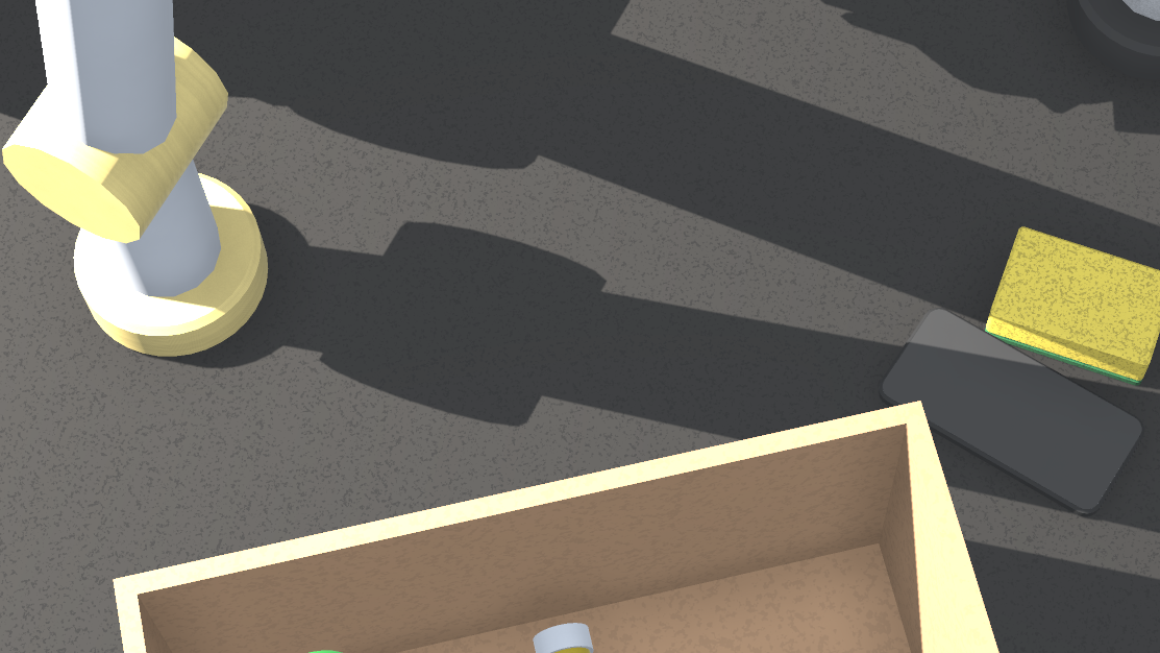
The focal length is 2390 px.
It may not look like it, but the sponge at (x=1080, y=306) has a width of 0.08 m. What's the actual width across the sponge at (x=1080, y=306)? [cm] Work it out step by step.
Actual span = 8.0 cm (your figure)
So the width is 8.0 cm.
